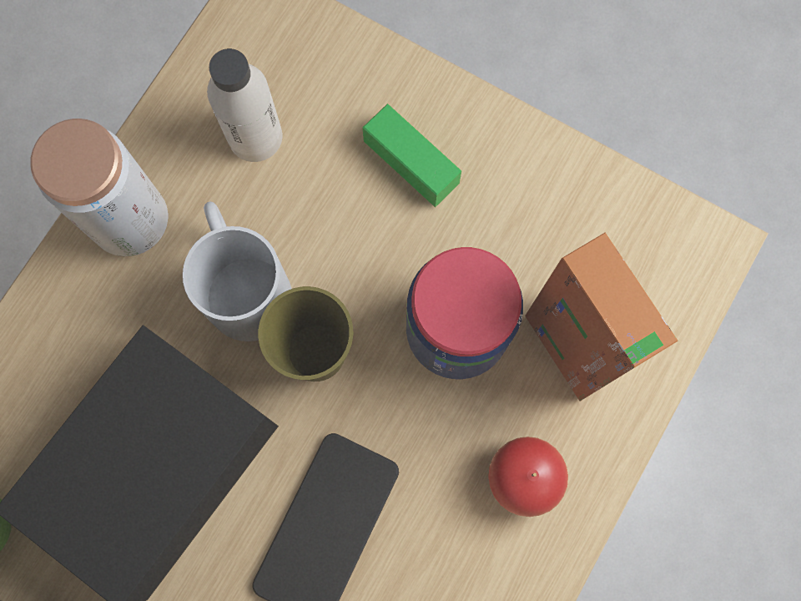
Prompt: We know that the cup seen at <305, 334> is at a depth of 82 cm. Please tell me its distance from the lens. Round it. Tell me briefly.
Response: 82 cm.

